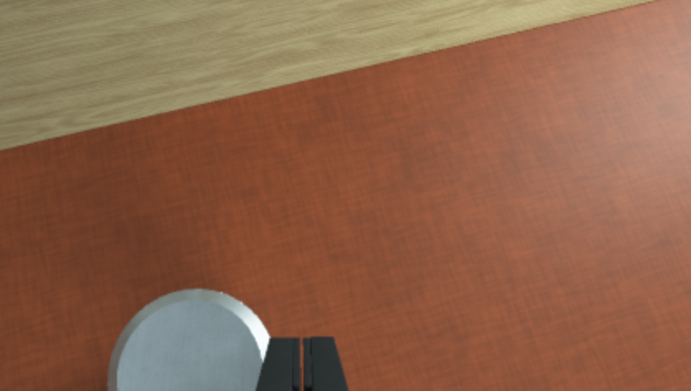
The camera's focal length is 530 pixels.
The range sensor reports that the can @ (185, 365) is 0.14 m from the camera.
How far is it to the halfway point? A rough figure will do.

0.07 m

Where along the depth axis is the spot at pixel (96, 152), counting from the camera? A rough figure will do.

0.27 m

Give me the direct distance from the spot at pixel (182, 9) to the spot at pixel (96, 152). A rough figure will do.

0.8 m

